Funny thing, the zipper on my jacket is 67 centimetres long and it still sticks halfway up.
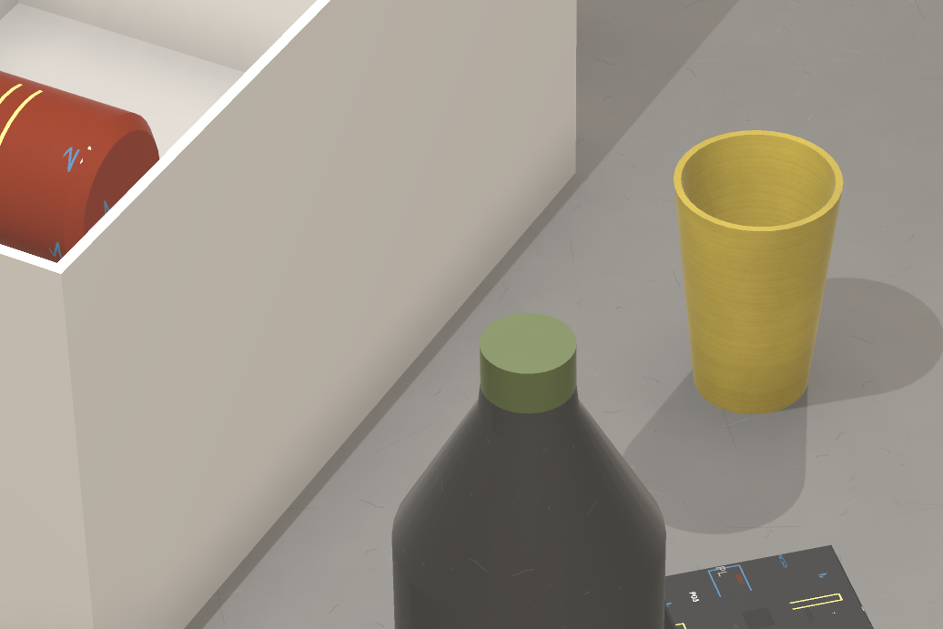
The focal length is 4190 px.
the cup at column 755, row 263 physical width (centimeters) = 6
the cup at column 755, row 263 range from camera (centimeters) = 169
